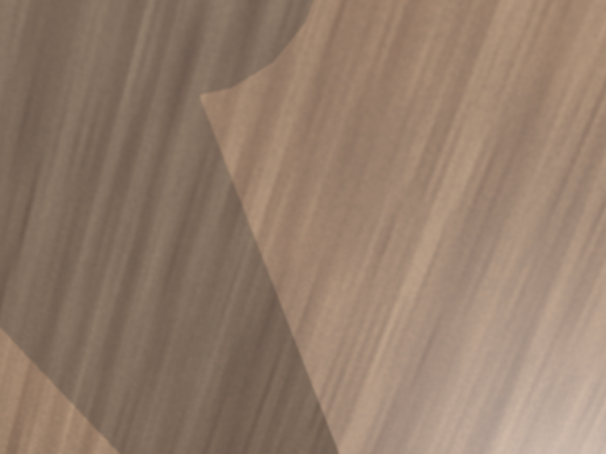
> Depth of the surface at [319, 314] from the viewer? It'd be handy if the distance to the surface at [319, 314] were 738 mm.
Roughly 112 mm
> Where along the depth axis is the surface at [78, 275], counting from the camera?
Roughly 113 mm
